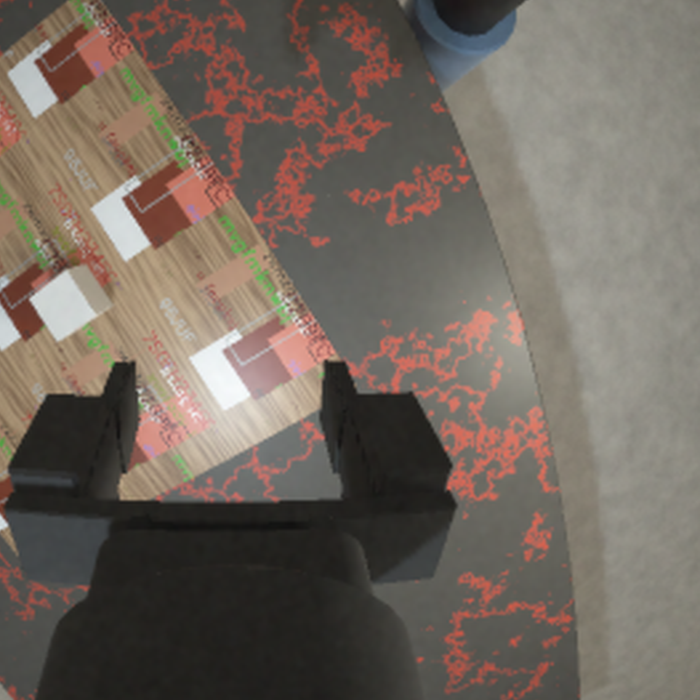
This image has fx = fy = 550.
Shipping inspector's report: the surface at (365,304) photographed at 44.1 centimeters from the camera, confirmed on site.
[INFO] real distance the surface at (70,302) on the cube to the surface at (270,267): 15.8 centimeters
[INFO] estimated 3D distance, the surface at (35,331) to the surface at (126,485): 16.2 centimeters
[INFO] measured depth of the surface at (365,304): 44.1 centimeters
